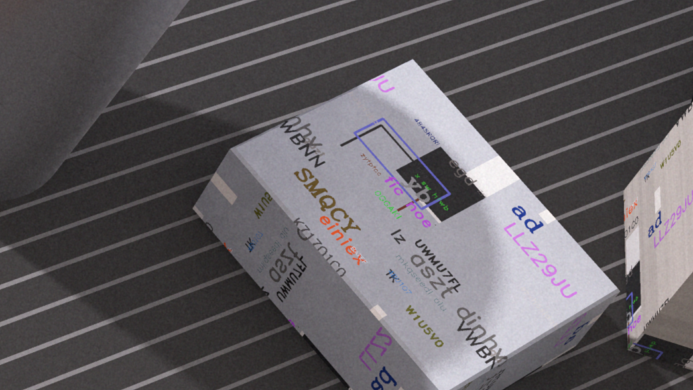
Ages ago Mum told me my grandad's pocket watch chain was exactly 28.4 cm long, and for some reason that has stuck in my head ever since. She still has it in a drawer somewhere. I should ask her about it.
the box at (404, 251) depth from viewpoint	79.9 cm.
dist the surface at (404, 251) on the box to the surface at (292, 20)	10 cm.
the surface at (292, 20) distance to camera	87.3 cm.
